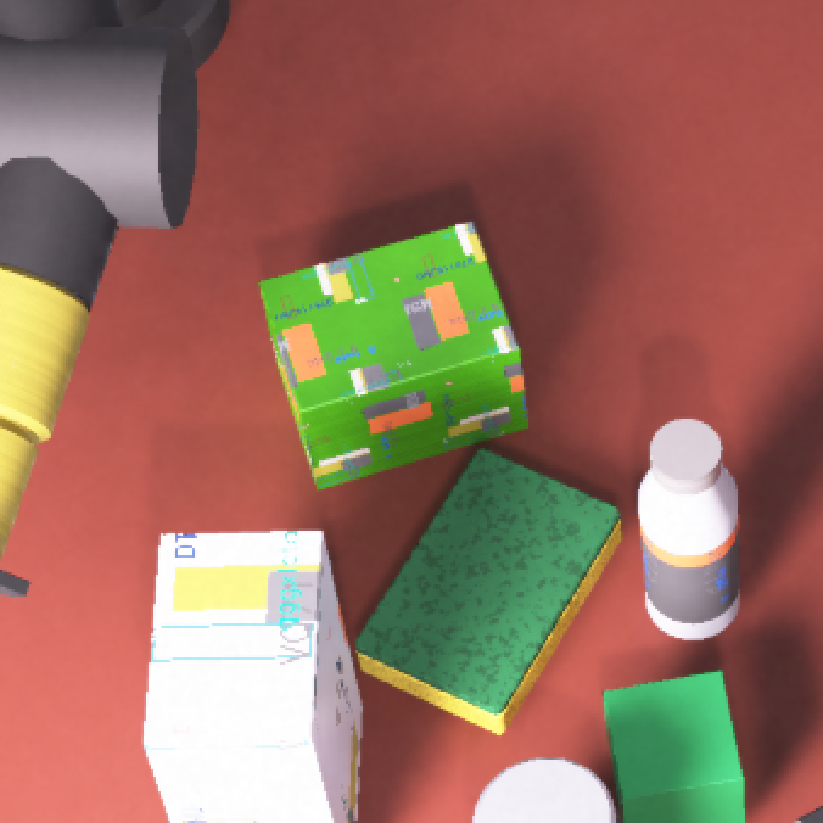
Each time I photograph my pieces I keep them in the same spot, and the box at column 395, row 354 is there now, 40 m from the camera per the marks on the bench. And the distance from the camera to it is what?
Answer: I think there's been a mix-up: it looks like 1.59 m, not 40 m.
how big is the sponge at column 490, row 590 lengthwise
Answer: It's about 0.12 m long.
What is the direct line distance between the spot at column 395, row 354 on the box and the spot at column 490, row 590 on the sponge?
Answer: Looks like 0.11 m.
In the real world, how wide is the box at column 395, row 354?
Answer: About 0.1 m across.
